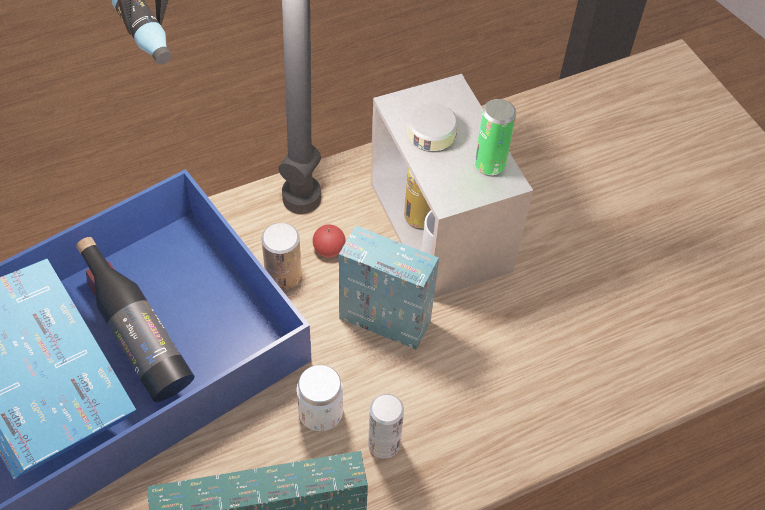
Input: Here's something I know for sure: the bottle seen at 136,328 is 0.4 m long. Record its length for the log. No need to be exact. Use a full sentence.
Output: The overall length of the bottle seen at 136,328 works out to 0.4 m.
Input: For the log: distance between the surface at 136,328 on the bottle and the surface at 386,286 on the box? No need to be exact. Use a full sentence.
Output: Measured point to point, the surface at 136,328 on the bottle and the surface at 386,286 on the box are 0.5 m apart.
